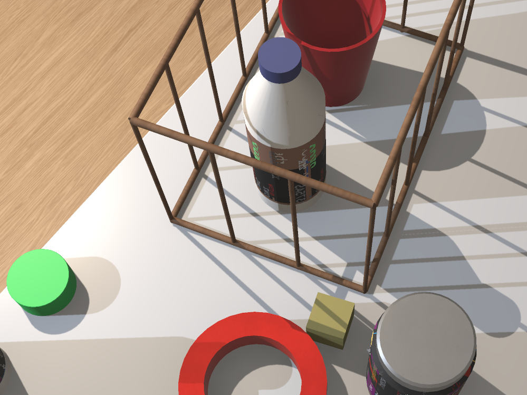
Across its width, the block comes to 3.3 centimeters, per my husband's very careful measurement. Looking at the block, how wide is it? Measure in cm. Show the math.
Actual span = 3.3 cm, as given
There's nothing to calculate: the width is 3.3 cm.
